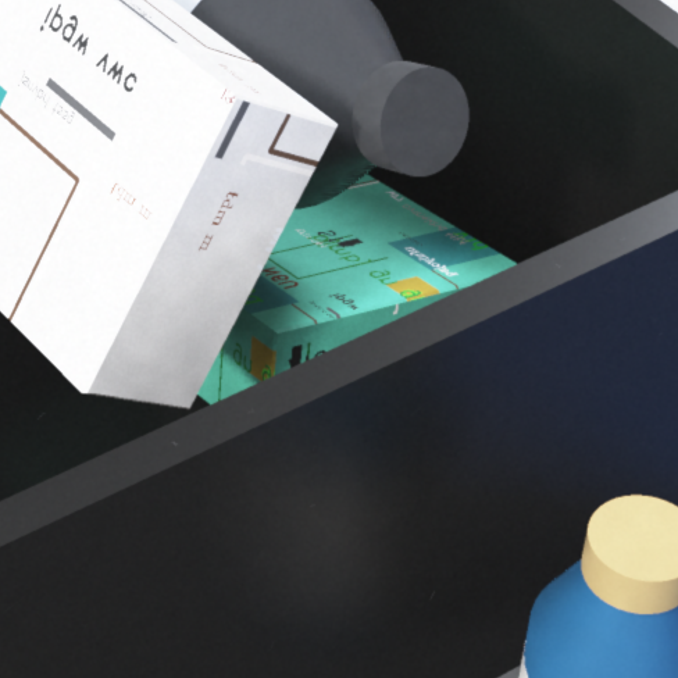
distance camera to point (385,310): 678 mm.
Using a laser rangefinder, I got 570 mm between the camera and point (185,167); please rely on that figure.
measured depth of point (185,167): 570 mm.
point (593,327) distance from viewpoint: 620 mm.
